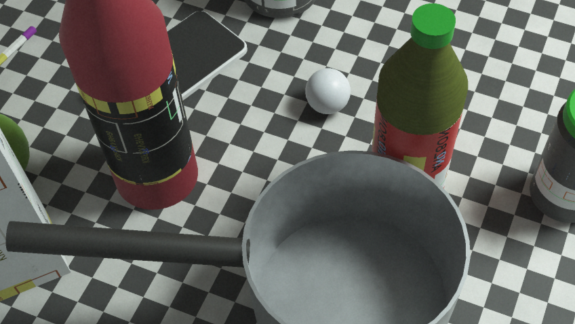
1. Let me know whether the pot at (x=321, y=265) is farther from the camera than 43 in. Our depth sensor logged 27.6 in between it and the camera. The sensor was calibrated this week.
Nope.
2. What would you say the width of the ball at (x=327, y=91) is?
The width across the ball at (x=327, y=91) works out to 1.6 in.
